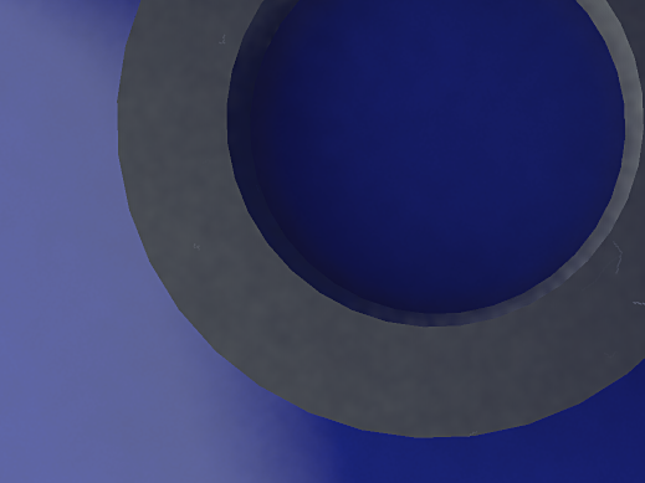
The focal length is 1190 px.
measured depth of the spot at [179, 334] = 245 mm
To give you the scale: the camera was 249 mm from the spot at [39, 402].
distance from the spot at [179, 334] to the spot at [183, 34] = 62 mm
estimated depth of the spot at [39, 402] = 249 mm
